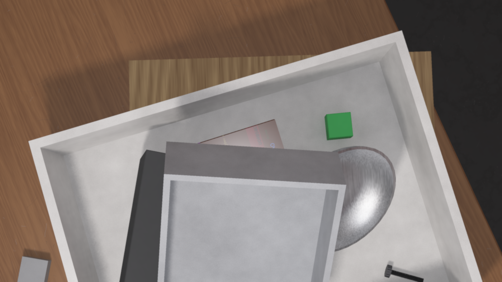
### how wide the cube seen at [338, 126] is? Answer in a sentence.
For the cube seen at [338, 126], the width is 2.9 cm.

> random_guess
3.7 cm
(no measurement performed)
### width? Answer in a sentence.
The cube seen at [338, 126] measures 2.9 cm across.

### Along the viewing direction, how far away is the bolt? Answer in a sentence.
The camera depth at the bolt is 101.5 cm.

